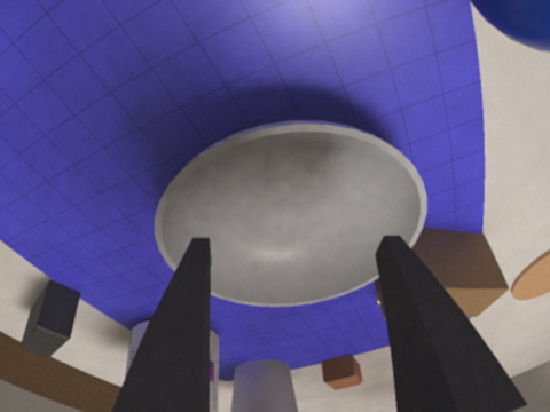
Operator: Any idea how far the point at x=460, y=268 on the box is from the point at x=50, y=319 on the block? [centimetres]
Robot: 25.9 centimetres
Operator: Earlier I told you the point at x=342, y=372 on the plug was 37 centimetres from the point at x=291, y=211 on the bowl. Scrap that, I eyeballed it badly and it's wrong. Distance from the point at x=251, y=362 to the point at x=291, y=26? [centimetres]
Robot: 31.5 centimetres
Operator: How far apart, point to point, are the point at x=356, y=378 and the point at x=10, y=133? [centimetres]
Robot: 35.7 centimetres
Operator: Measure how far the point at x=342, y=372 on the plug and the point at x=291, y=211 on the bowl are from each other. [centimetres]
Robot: 23.4 centimetres
